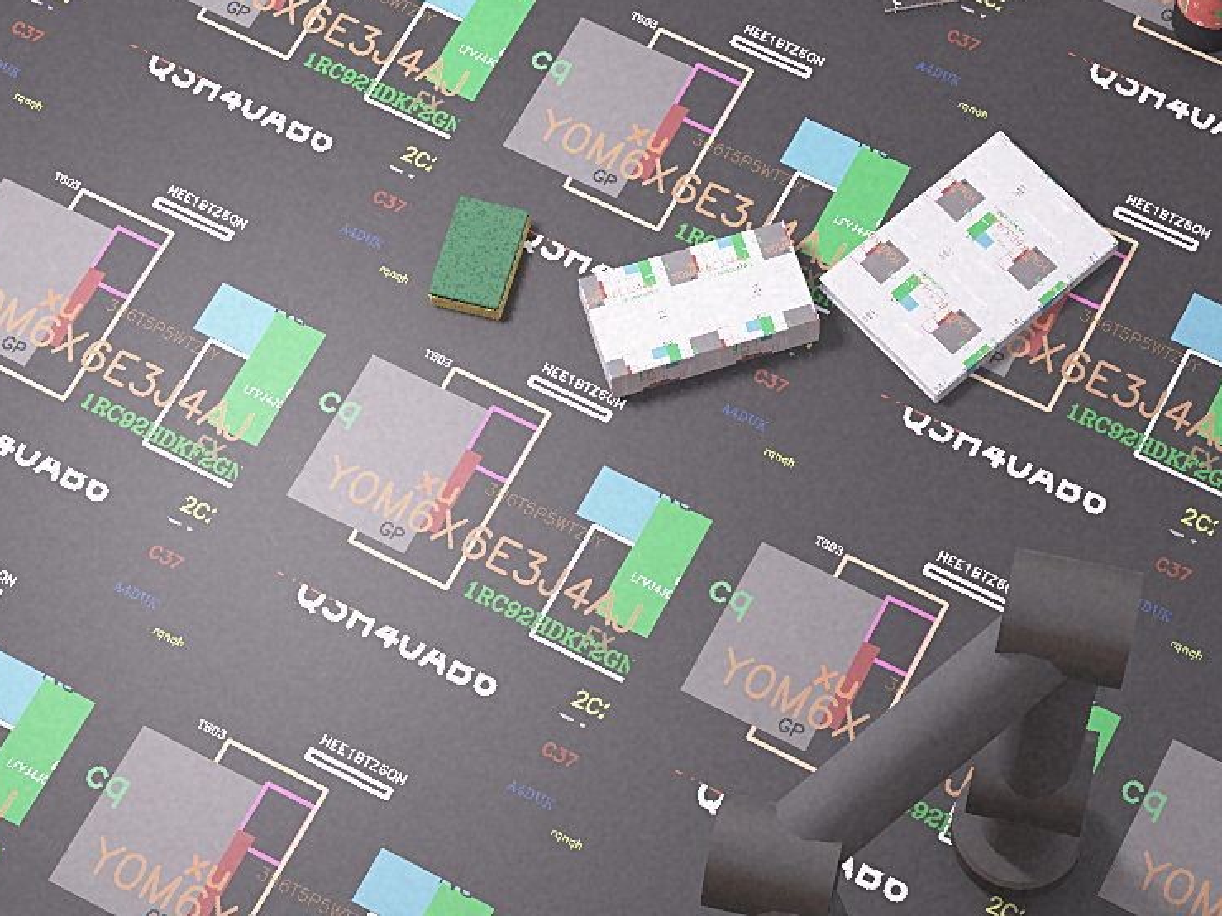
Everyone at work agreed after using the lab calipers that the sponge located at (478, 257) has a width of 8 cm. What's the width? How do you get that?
Physical span = 8.0 cm (from the question)
Answer: 8.0 cm
